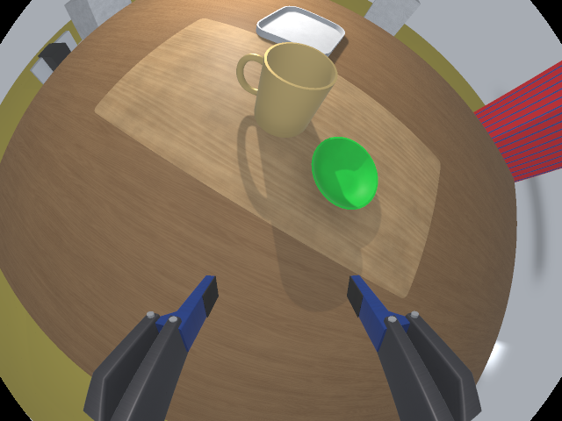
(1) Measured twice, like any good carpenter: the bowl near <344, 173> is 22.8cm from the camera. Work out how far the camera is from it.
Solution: 22.8cm
